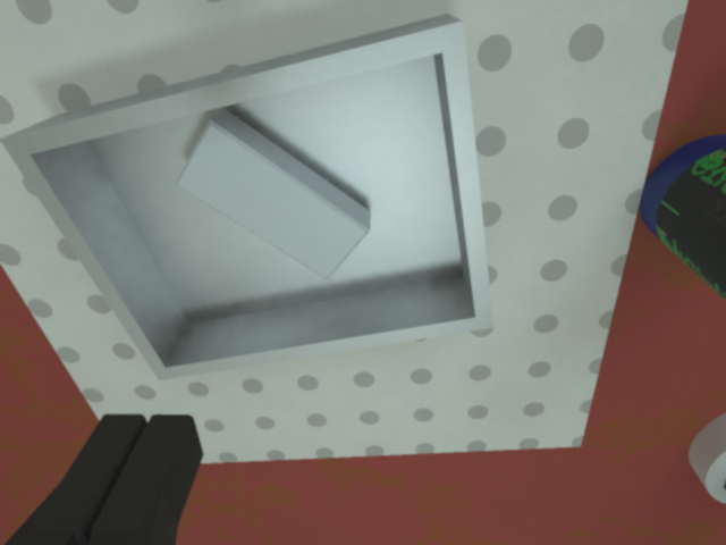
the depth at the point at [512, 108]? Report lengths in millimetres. 187 mm.
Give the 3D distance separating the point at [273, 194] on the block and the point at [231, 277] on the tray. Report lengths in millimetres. 67 mm.
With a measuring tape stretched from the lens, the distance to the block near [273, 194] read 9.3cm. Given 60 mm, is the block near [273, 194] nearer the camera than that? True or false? False.
